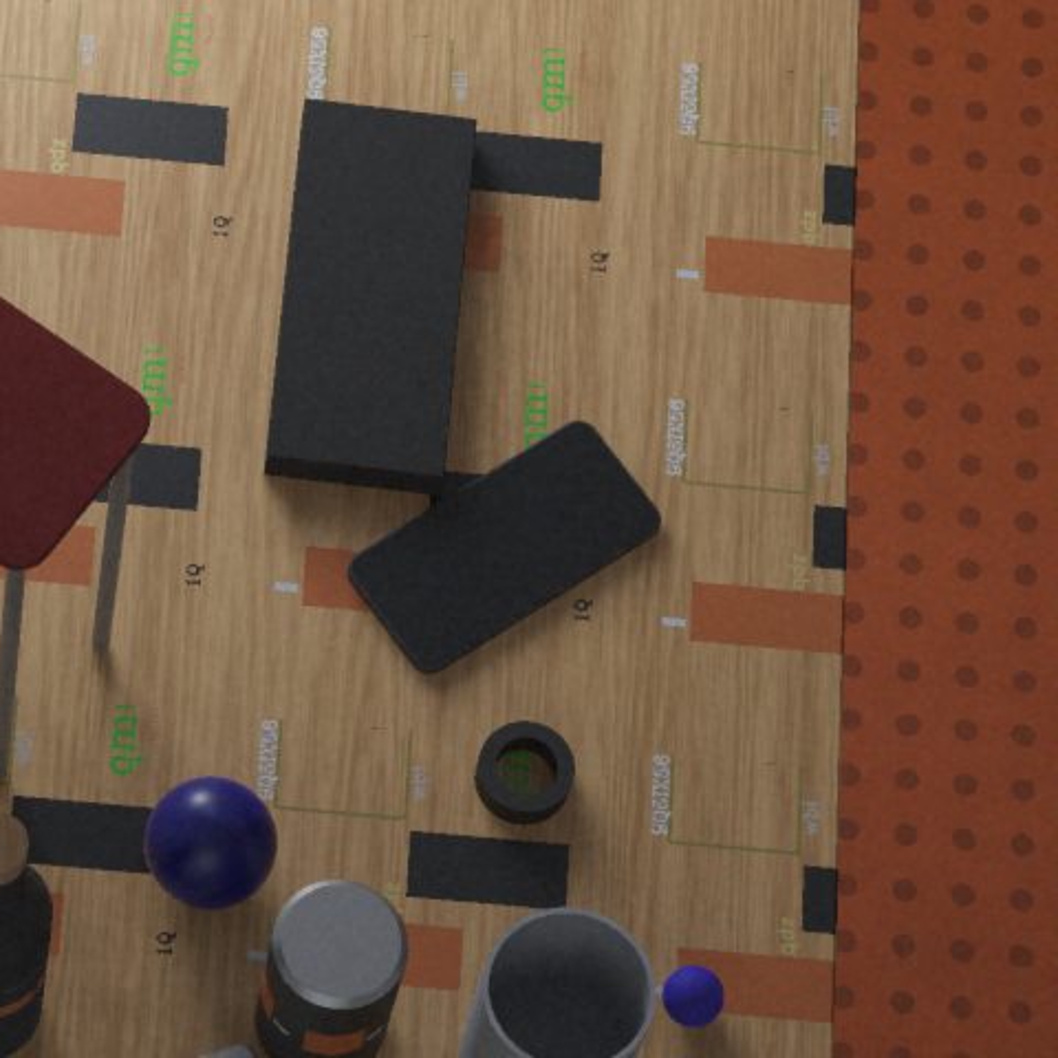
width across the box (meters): 0.09
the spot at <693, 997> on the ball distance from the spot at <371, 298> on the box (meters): 0.42
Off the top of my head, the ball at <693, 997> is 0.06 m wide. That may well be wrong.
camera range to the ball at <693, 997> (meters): 2.8
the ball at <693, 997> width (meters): 0.03
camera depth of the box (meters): 2.94
